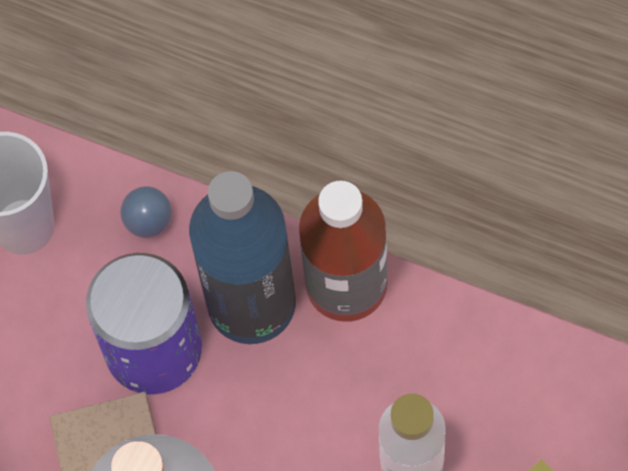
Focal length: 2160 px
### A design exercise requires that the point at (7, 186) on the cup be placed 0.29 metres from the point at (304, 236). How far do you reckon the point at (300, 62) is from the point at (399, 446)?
Approx. 1.22 metres.

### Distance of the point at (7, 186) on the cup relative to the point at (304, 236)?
Approx. 0.26 metres.

